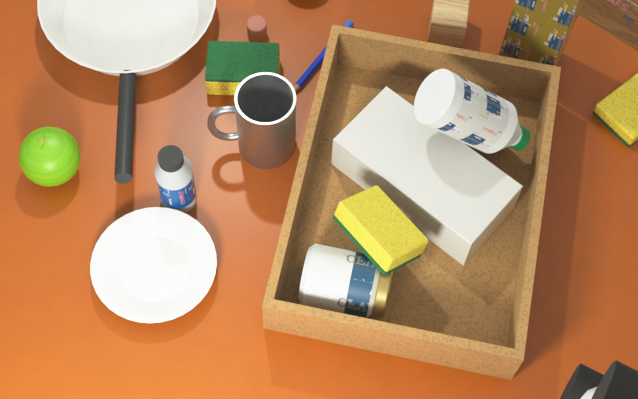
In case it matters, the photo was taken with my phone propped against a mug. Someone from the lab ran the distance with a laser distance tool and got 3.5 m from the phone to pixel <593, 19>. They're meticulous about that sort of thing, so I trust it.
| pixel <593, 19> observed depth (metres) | 3.5 |
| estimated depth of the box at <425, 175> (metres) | 1.71 |
